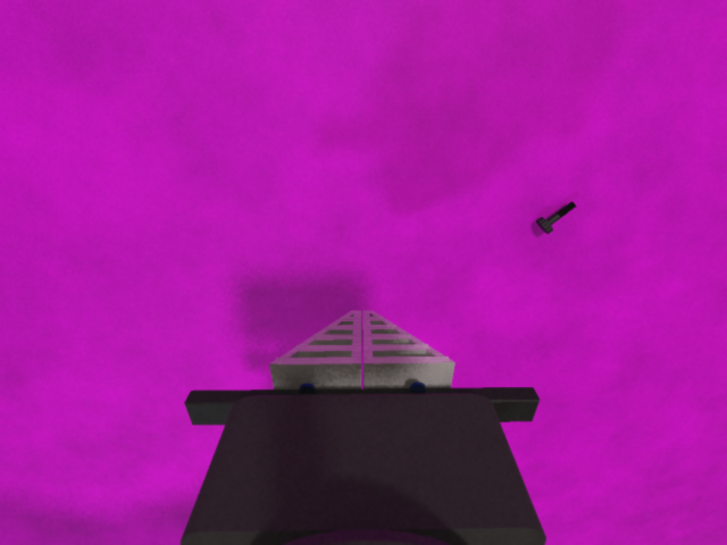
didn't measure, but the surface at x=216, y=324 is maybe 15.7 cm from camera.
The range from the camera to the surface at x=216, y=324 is 21 cm.
